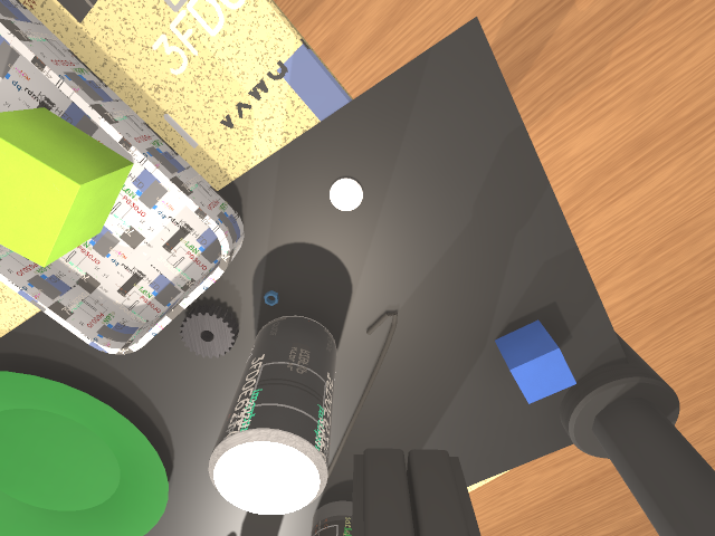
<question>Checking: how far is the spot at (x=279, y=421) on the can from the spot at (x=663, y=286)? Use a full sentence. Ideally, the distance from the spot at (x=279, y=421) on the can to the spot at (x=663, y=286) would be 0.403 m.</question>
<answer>Going straight from the spot at (x=279, y=421) on the can to the spot at (x=663, y=286) covers 1.477 m.</answer>
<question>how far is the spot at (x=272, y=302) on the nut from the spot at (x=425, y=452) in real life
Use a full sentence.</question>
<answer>The 3D distance between the spot at (x=272, y=302) on the nut and the spot at (x=425, y=452) comes to 0.254 m.</answer>
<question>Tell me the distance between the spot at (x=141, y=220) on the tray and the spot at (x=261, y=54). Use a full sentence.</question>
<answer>The direct distance between the spot at (x=141, y=220) on the tray and the spot at (x=261, y=54) works out to 0.139 m.</answer>
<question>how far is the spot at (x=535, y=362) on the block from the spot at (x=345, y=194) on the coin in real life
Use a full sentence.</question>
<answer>The distance from the spot at (x=345, y=194) on the coin to the spot at (x=535, y=362) on the block is 0.18 m.</answer>
